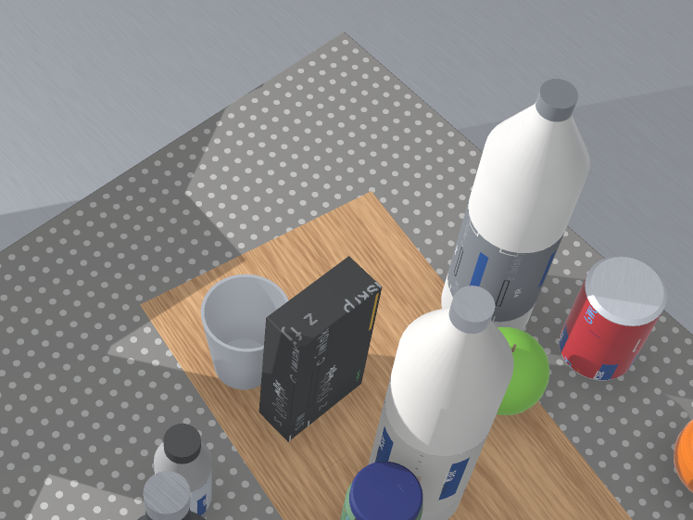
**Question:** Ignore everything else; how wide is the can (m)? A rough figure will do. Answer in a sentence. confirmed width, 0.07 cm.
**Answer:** 0.07 cm can't be right. It looks like about 0.07 m.

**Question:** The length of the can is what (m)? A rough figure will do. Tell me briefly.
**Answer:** Somewhere around 0.12 m.

